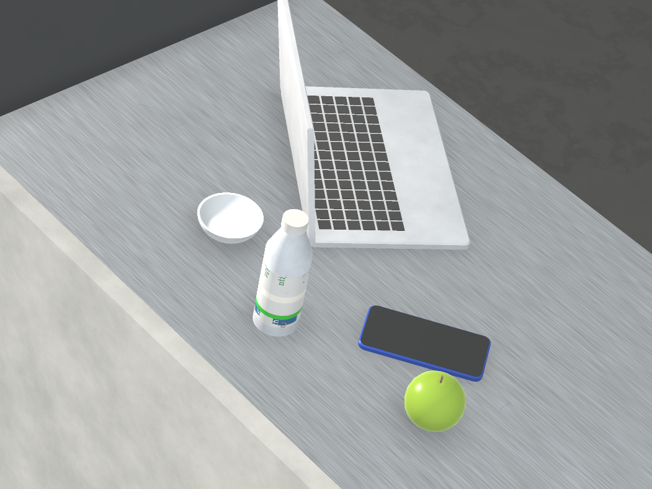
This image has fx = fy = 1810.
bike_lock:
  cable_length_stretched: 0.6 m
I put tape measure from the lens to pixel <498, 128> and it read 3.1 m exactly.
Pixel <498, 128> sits 3.1 m from the camera.
